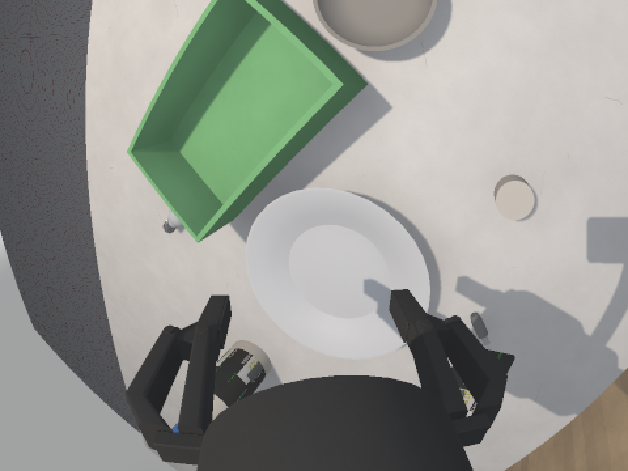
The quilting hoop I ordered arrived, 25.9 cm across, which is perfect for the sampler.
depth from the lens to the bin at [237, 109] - 27 cm.
